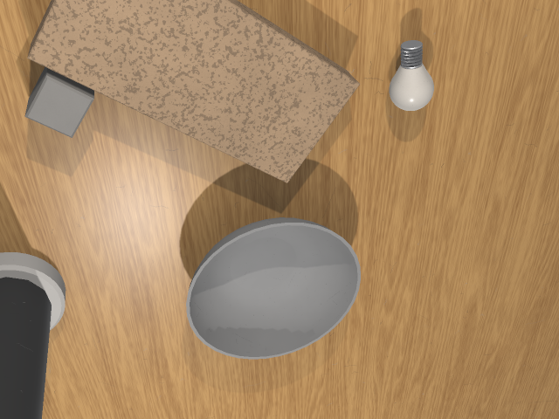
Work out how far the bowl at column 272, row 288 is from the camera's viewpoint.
57.9 cm

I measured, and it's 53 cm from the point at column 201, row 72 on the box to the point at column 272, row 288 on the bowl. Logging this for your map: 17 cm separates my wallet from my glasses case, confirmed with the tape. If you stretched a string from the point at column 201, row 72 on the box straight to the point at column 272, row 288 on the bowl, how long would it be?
53 cm

